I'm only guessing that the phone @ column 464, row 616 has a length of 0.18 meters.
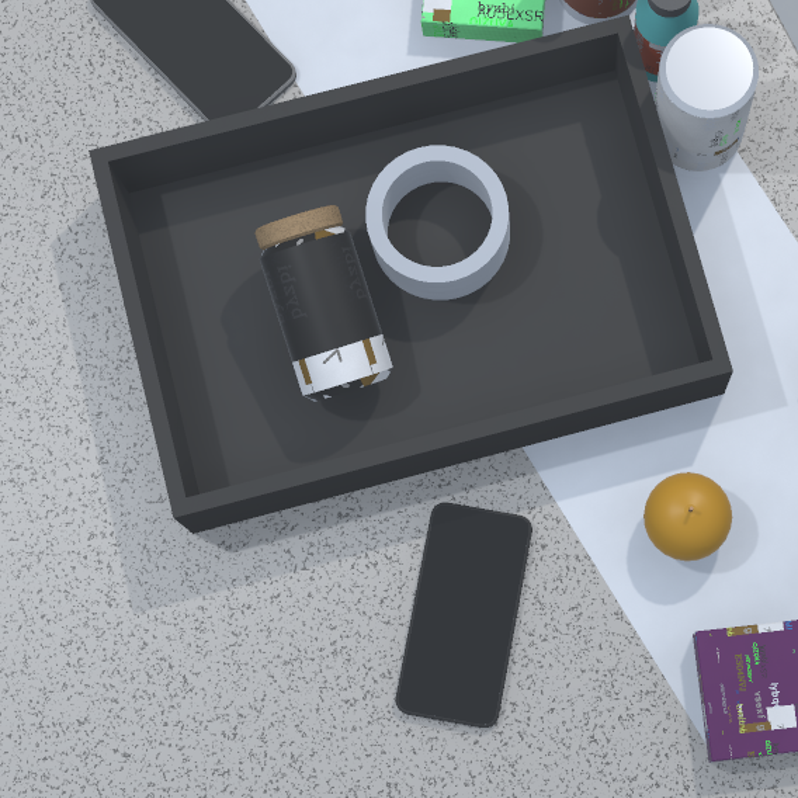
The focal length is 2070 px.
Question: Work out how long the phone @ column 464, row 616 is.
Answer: about 0.14 meters

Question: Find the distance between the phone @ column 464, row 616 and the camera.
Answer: about 1.4 meters

